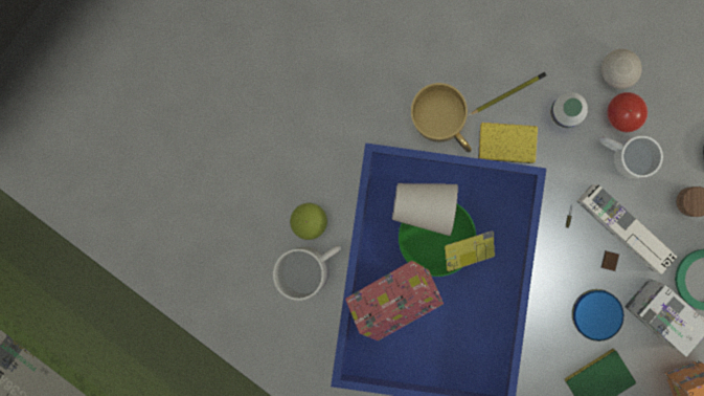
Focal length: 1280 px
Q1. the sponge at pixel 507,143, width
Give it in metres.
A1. 0.06m

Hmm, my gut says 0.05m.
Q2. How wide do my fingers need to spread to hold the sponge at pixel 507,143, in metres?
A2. 0.06m

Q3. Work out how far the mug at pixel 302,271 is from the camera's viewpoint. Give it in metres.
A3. 2.15m

